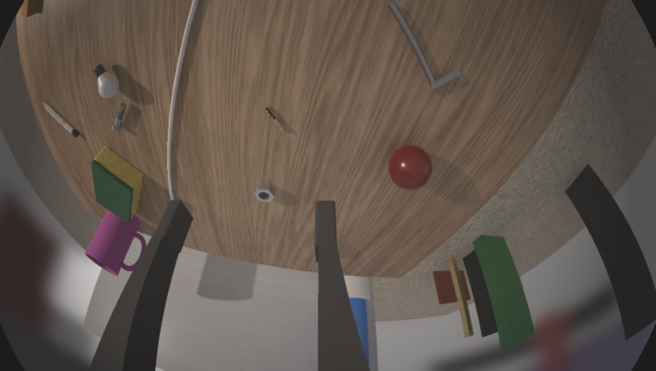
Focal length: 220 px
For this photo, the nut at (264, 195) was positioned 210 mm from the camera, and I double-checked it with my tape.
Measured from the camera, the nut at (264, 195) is 210 mm away.
